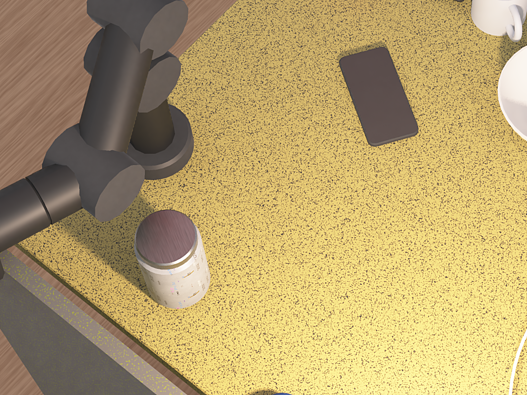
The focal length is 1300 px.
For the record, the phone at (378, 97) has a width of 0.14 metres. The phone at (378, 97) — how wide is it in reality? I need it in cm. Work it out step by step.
Physical span ≈ 14.0 cm (from the question)
There's nothing to calculate: the width is 14.0 cm.
